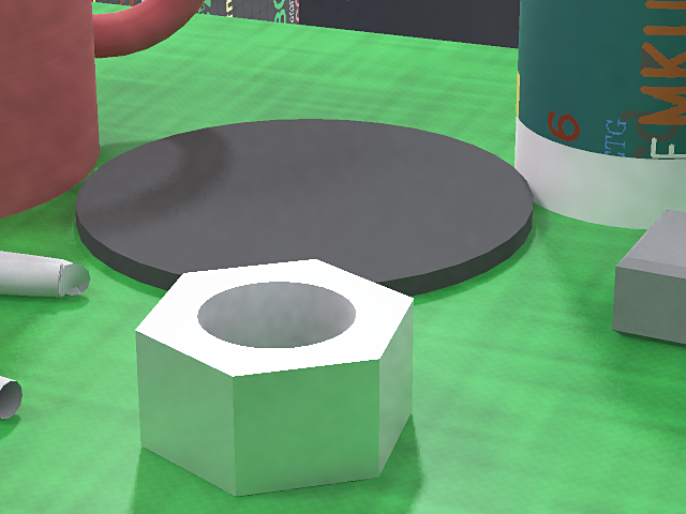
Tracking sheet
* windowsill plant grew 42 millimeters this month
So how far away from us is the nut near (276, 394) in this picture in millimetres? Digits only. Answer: 282
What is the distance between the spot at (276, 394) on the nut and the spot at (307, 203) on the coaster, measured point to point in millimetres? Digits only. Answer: 108
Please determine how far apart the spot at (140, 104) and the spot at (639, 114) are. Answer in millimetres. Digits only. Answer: 133
